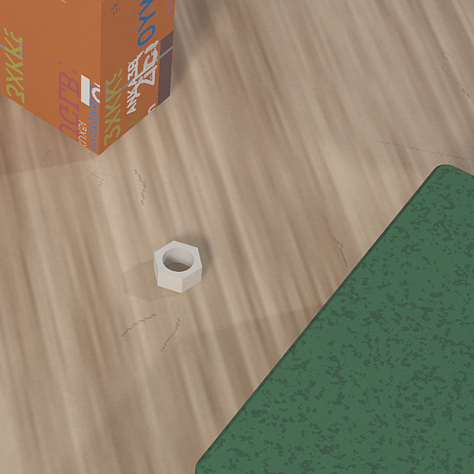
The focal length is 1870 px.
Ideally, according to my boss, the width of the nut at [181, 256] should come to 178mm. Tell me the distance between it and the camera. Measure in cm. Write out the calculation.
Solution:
Actual size ≈ 1.0 cm
Edge pixels: (154, 271), (200, 261)
Size in pixels = √((200 - 154)² + (271 - 261)²) = 47 px
Distance from the camera = focal length · actual size / size in pixels = 1870 · 1.0 / 47 = 39.8 cm
